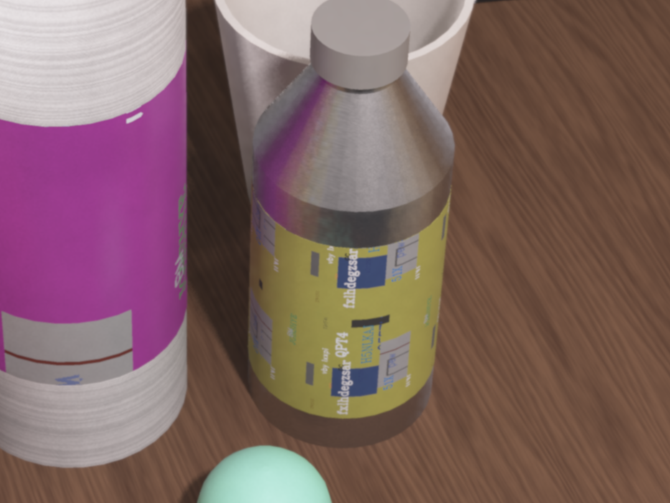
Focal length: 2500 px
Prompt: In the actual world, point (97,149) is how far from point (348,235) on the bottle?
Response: 0.086 metres

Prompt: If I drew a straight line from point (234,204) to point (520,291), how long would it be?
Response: 0.111 metres

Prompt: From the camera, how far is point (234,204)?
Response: 0.92 metres

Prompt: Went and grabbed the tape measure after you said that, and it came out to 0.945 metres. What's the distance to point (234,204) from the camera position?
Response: 0.945 metres

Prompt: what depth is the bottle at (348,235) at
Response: 0.789 metres

